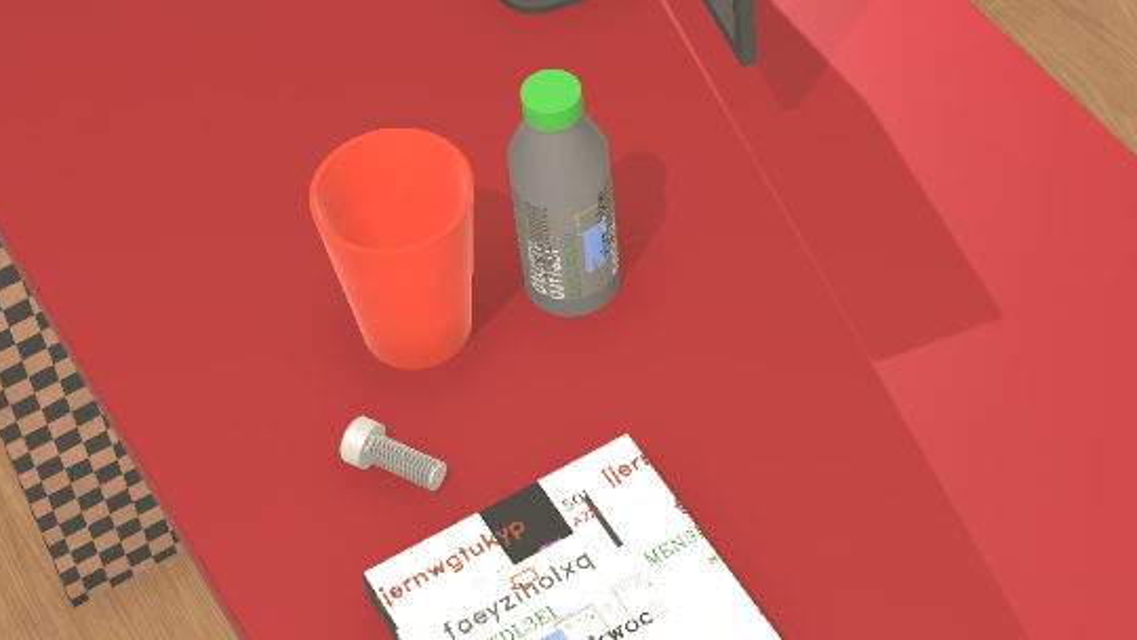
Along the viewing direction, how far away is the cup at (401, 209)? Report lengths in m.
approximately 1.32 m
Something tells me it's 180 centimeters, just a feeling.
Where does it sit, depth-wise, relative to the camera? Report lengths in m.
approximately 1.32 m
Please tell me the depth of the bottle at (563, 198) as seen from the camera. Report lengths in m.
approximately 1.26 m
